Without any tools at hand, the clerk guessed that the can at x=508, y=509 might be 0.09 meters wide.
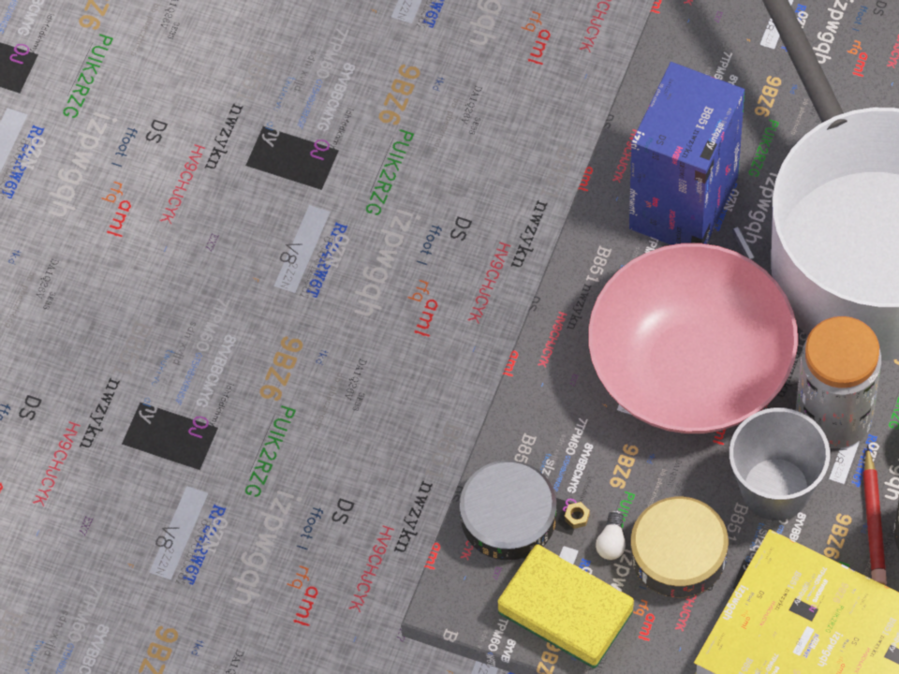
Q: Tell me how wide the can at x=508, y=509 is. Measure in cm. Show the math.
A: Depth ≈ 389.1 cm
Edge pixels: (460, 510), (555, 510)
Size in the image = 555 - 460 = 95 px
Focal length ≈ 4440 px
Physical size = depth × size in the image / focal length = 389.1 × 95 / 4440 = 8.3 cm
